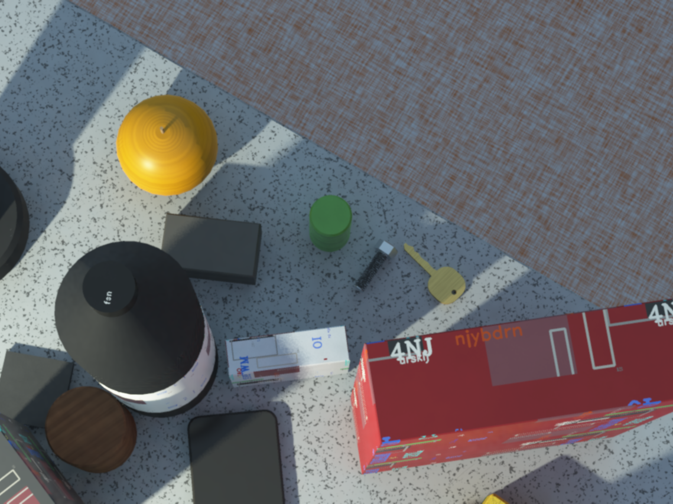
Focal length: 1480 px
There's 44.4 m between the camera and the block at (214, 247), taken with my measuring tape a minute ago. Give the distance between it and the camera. I think there's been a mix-up: it looks like 44.4 inches, not 44.4 m.
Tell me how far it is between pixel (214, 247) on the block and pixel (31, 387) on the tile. ~7 inches.
